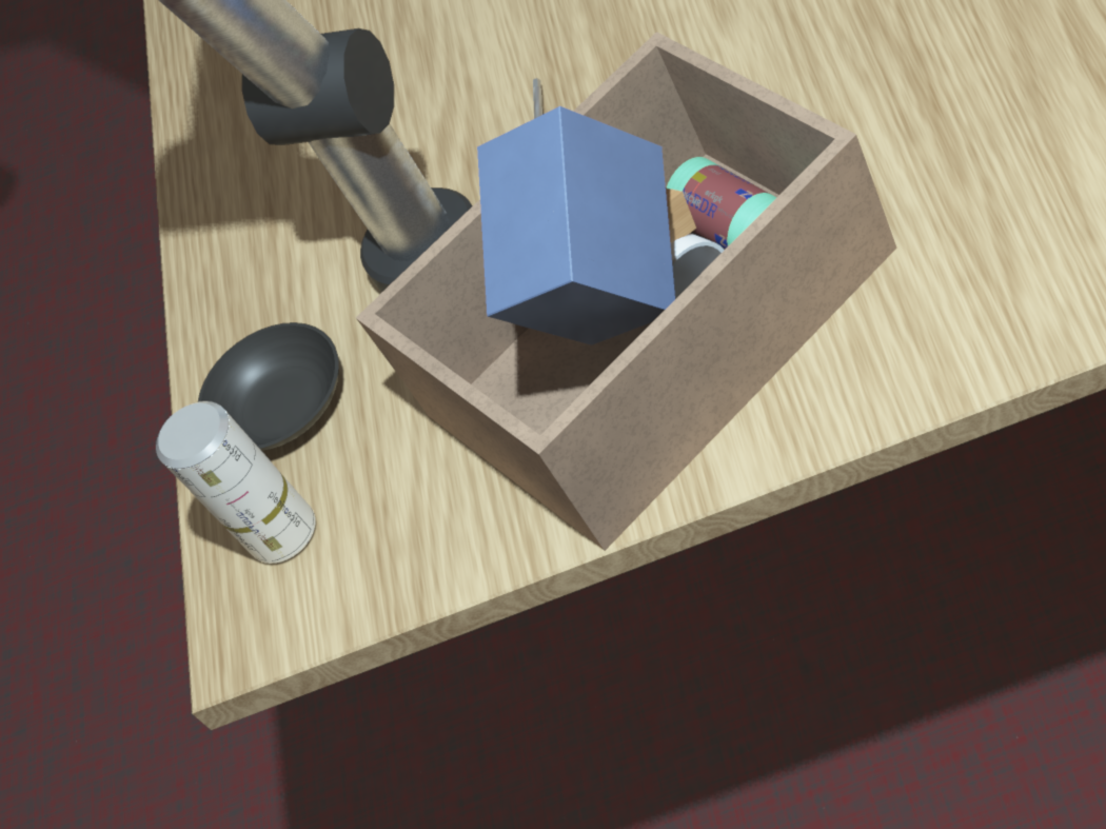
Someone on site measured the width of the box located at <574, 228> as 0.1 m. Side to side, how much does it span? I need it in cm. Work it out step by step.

Physical size ≈ 10.0 cm (given)
So the width is 10.0 cm.
